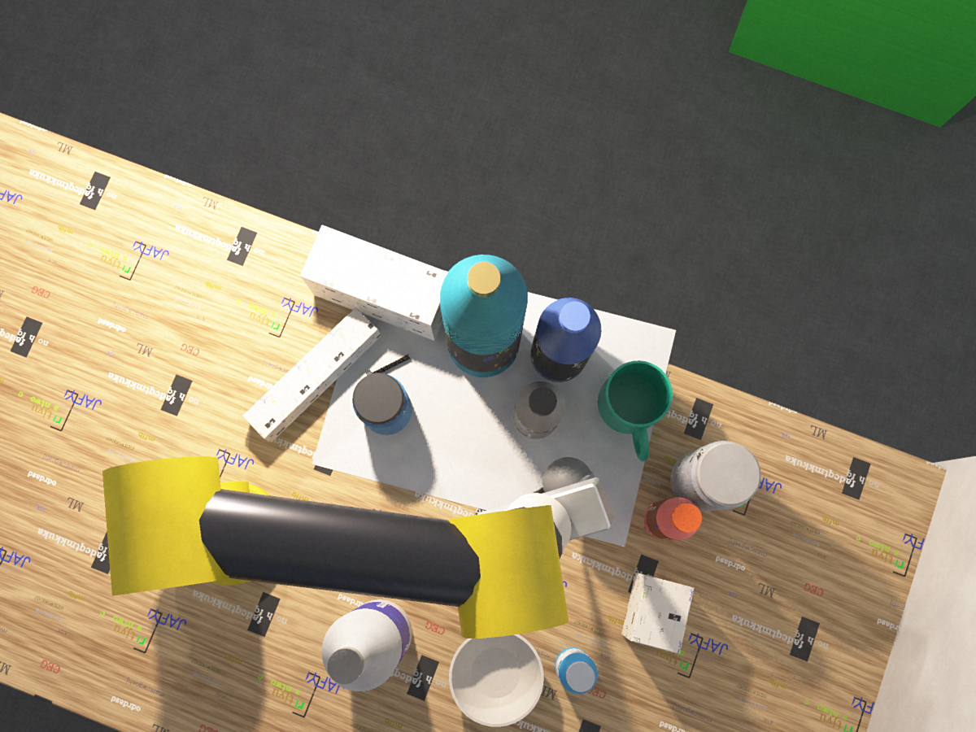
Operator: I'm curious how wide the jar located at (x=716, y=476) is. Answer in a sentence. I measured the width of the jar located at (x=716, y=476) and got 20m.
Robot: I think there's been a mix-up: it looks like 0.07m, not 20m.
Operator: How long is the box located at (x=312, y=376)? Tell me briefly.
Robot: Estimated 0.18m.
